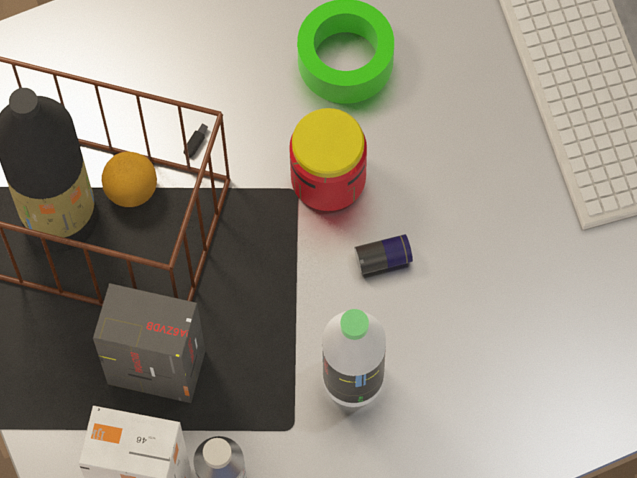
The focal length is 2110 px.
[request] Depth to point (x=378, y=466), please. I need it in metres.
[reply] Roughly 2.35 metres.
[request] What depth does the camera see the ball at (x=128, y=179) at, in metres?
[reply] Depth: 2.41 metres.
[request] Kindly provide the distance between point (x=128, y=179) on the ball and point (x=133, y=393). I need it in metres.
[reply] It comes to 0.24 metres.
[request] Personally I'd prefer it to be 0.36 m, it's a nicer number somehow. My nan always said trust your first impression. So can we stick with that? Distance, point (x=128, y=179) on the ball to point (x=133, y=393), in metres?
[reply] approx 0.24 metres
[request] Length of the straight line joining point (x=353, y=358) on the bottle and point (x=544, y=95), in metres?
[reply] That's roughly 0.46 metres.
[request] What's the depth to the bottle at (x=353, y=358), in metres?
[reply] Looks like 2.24 metres.
